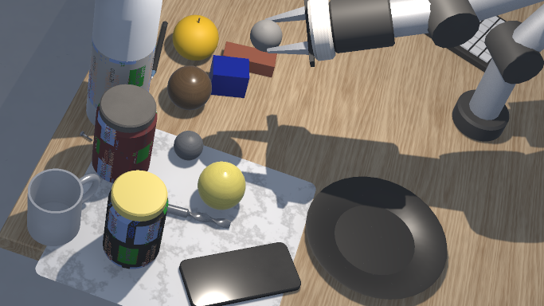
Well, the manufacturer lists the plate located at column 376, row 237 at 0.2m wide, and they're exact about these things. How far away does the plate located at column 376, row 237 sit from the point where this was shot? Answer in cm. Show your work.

True size ≈ 20.0 cm (given)
Edge pixels: (312, 201), (440, 274)
Apparent size = √((440 − 312)² + (274 − 201)²) = 147 px
Focal length ≈ 1010 px
Distance from the camera = focal length × true size / apparent size = 1010 × 20.0 / 147 = 137.4 cm
